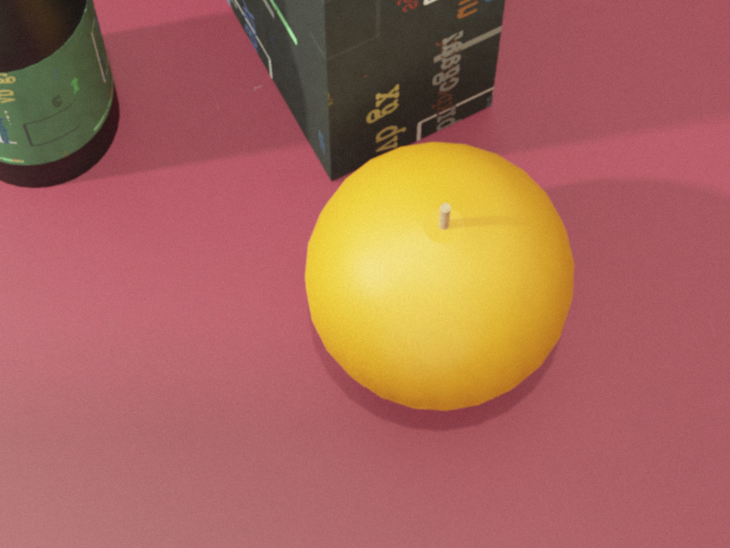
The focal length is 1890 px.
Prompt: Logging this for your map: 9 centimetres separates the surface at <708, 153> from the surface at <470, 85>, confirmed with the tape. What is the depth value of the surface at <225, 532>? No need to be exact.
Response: That's 62 centimetres.

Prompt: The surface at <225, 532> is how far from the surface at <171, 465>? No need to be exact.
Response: Straight line: 3 centimetres.

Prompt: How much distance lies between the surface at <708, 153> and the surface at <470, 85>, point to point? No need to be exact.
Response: 9 centimetres

